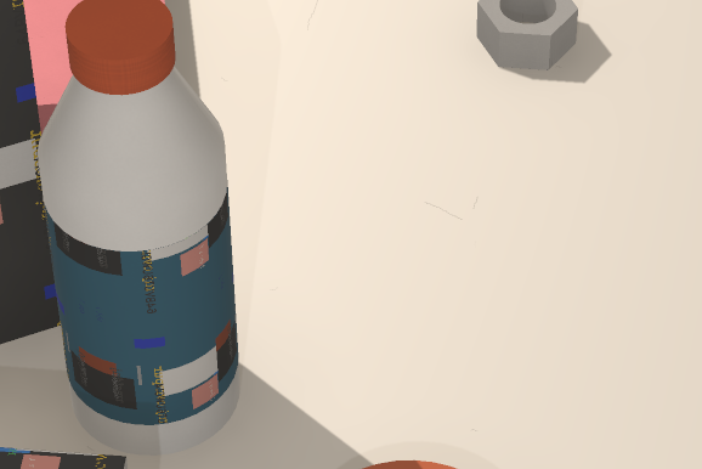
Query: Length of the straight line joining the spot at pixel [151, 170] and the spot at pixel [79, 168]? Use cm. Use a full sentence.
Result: From the spot at pixel [151, 170] to the spot at pixel [79, 168] it is 2.1 cm.
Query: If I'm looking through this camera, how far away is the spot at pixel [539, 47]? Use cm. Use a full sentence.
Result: Relative to the camera, the spot at pixel [539, 47] sits at a depth of 92.7 cm.
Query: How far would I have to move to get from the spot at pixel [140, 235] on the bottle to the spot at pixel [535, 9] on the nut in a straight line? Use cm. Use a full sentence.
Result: Taking depth into account, the spot at pixel [140, 235] on the bottle and the spot at pixel [535, 9] on the nut are 26.1 cm apart.
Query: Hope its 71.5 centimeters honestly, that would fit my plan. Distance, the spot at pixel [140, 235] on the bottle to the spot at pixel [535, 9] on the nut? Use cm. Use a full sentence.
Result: Measured in 3D, the distance from the spot at pixel [140, 235] on the bottle to the spot at pixel [535, 9] on the nut is 26.1 cm.
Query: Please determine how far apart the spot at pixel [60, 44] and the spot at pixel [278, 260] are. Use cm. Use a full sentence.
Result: The distance from the spot at pixel [60, 44] to the spot at pixel [278, 260] is 13.6 cm.
